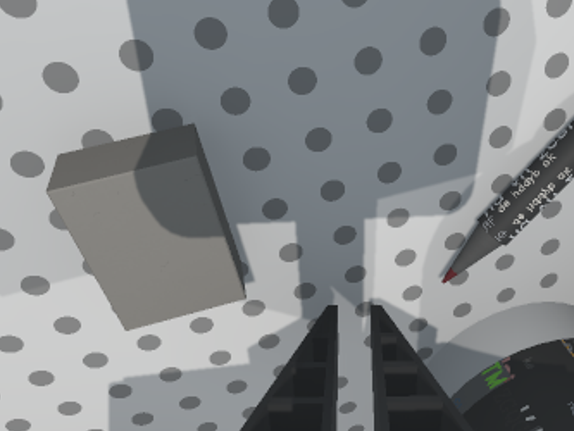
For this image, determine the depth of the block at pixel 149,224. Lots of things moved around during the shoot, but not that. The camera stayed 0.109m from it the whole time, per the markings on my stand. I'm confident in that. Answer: 0.109m
